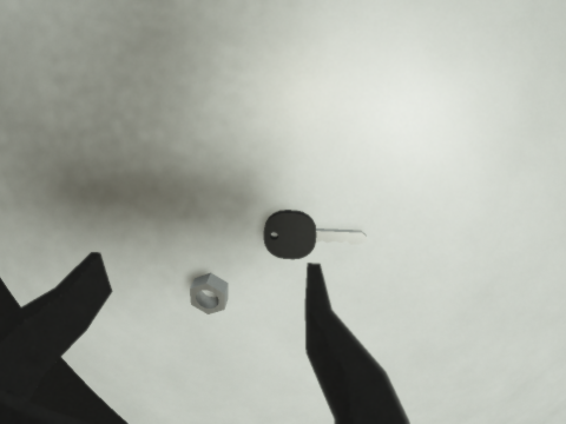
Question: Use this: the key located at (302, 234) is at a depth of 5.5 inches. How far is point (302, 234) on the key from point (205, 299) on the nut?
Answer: about 2.3 inches

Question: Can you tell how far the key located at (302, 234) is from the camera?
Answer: 5.5 inches

